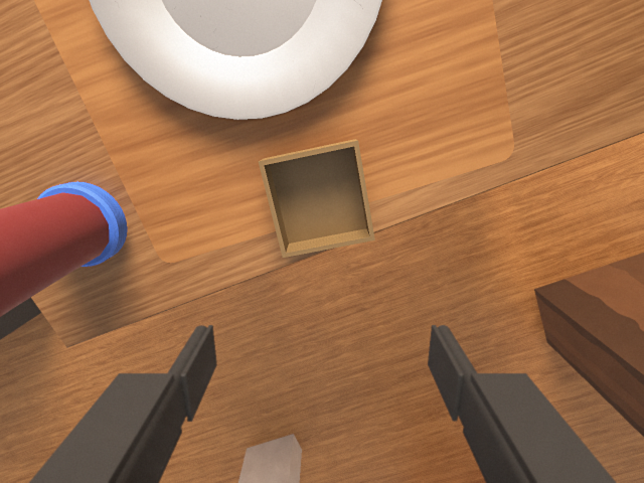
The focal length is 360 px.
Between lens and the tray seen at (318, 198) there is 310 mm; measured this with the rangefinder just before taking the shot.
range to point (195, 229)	322 mm
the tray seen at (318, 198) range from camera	310 mm
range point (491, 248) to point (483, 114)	908 mm
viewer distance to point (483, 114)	290 mm
